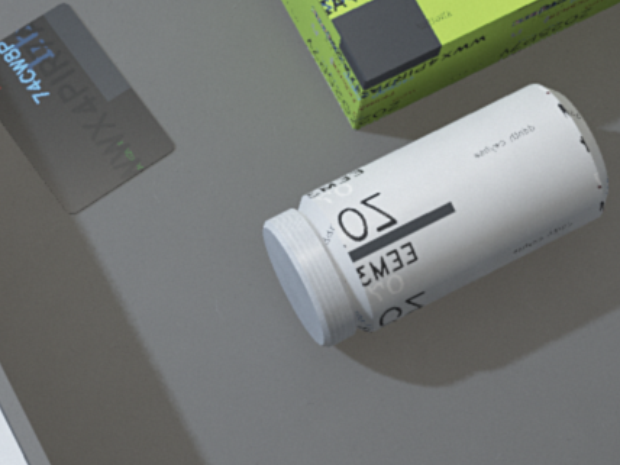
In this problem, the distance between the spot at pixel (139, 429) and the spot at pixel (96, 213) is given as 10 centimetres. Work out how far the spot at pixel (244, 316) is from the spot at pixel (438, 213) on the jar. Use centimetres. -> approximately 10.4 centimetres
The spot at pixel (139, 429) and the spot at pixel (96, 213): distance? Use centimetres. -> 10 centimetres
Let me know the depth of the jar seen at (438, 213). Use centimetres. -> approximately 87 centimetres
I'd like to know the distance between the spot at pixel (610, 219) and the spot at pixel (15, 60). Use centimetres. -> approximately 27.6 centimetres
